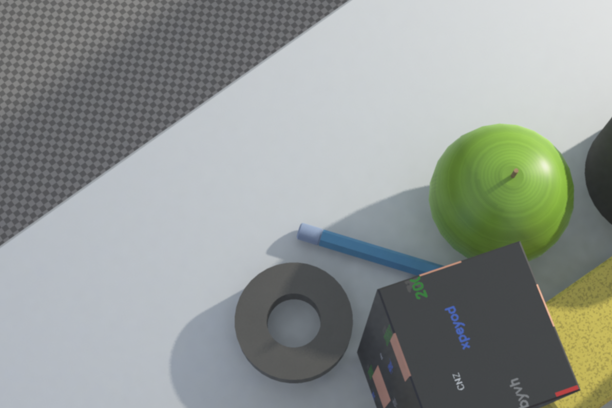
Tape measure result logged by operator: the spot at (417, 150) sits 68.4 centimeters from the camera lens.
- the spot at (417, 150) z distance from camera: 68.4 centimeters.
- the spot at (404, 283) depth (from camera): 46.3 centimeters.
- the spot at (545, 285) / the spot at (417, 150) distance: 11.4 centimeters.
